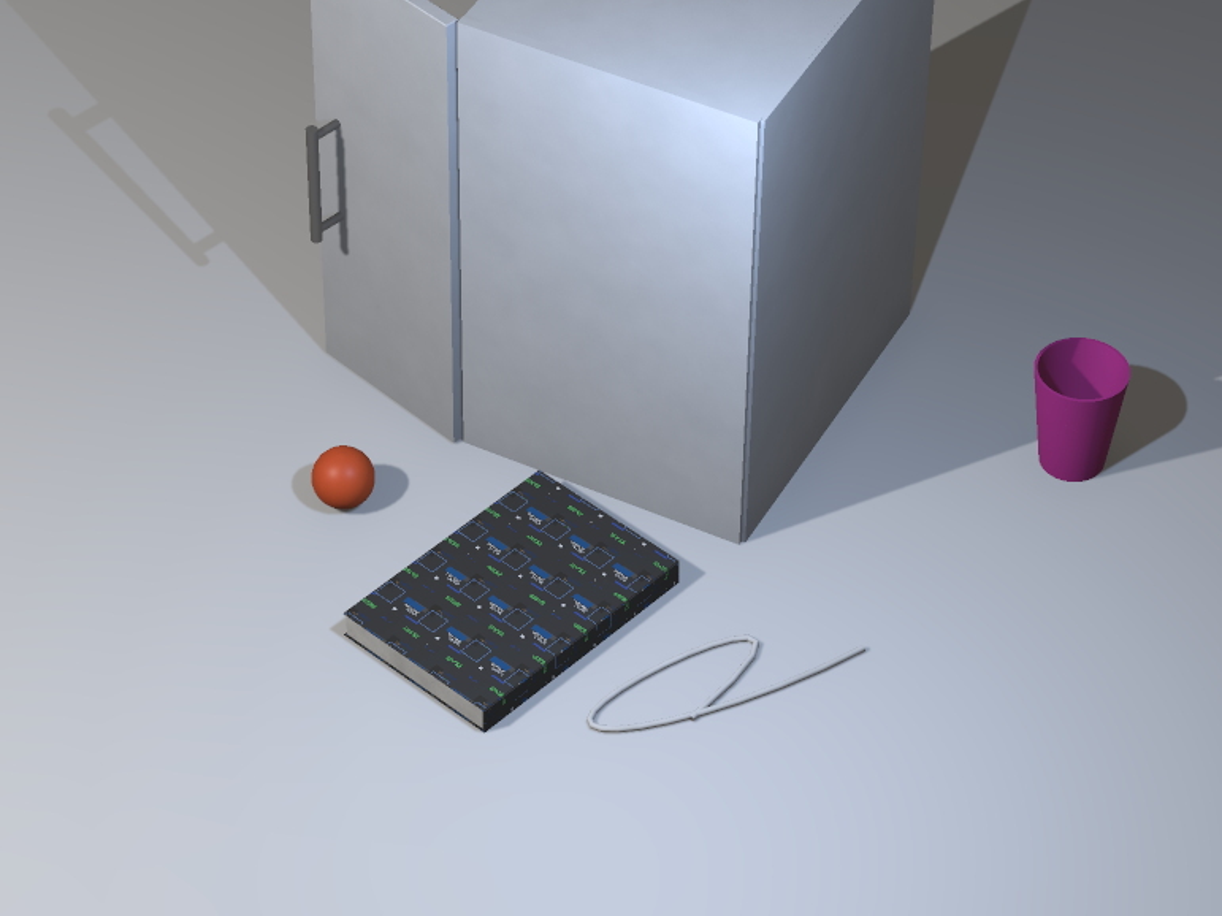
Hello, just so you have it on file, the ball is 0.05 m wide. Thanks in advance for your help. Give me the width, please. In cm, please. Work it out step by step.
Physical span: about 5.0 cm (given)
No estimate is needed, so the answer is 5.0 cm.
